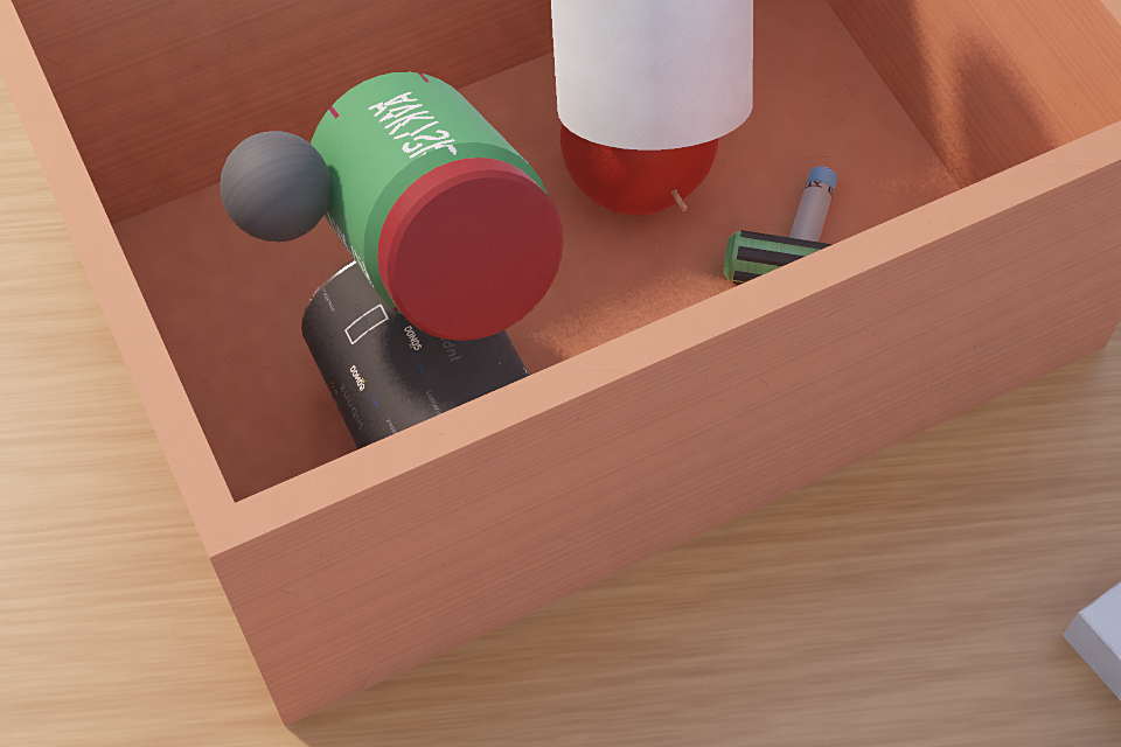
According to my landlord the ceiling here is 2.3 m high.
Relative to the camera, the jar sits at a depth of 0.614 m.
